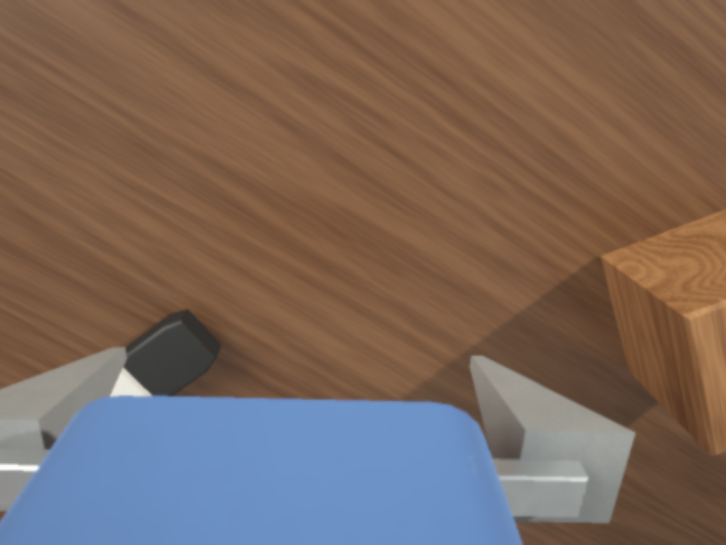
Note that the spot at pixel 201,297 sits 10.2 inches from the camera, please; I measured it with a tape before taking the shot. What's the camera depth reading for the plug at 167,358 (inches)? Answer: 9.9 inches
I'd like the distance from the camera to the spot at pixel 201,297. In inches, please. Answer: 10.2 inches
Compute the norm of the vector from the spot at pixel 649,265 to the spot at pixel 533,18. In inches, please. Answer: 4.4 inches
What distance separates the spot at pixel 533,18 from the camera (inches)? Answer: 8.9 inches
